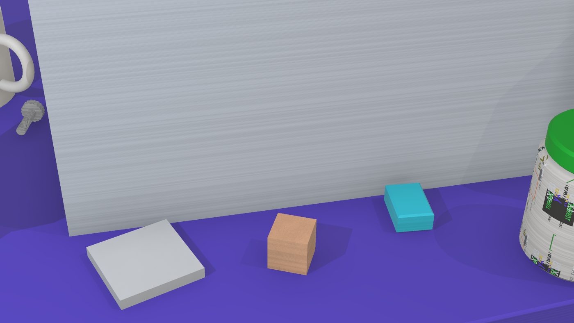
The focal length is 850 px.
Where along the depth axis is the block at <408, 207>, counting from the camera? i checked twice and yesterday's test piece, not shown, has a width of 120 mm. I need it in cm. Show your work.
Physical size ≈ 3.1 cm
Opposite edges: (388, 209), (429, 205)
Size in pixels = √((429 - 388)² + (209 - 205)²) = 41 px
Distance = focal length · physical size / size in pixels = 850 · 3.1 / 41 = 64.3 cm
